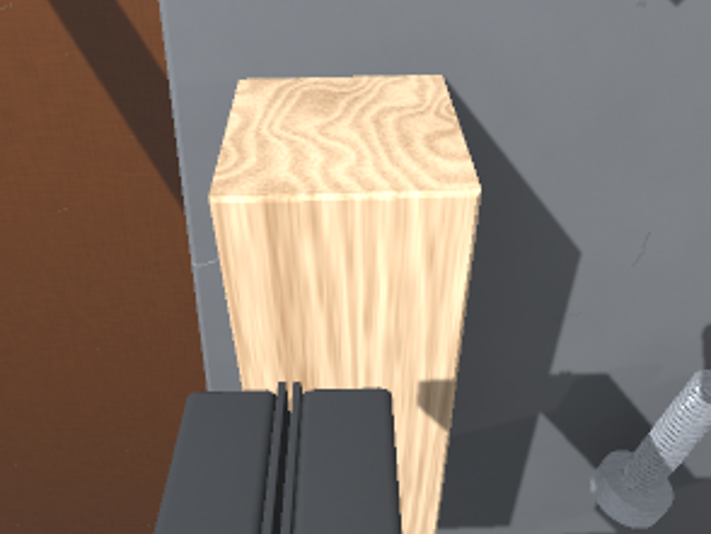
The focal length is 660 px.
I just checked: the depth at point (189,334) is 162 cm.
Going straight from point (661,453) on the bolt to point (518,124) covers 17 cm.
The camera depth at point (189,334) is 162 cm.
